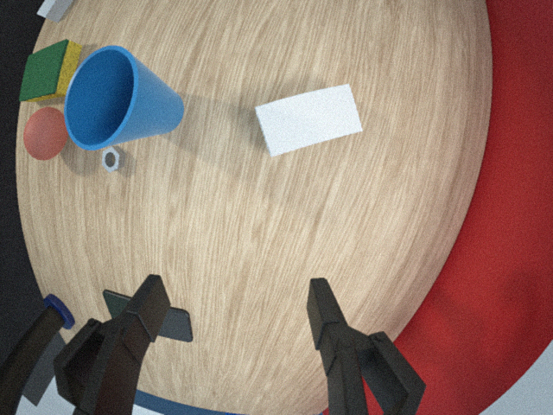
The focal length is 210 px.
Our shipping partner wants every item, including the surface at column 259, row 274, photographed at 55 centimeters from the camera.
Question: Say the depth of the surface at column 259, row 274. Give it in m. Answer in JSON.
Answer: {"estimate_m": 0.248}

